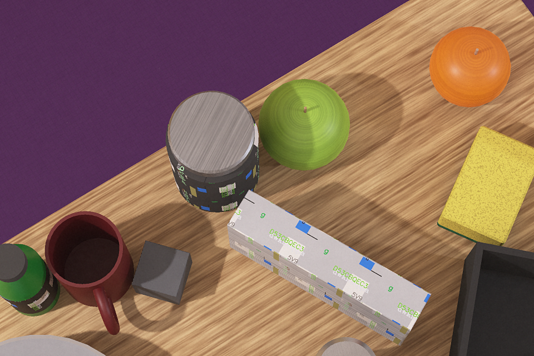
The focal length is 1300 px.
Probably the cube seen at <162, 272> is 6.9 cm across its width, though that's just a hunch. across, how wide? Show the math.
Depth ~ 114.9 cm
Endpoints: (137, 265), (186, 279)
Span in pixels = sqrt((186 - 137)**2 + (279 - 265)**2) = 51 px
Physical span = depth * span in pixels / focal length = 114.9 * 51 / 1300 = 4.5 cm
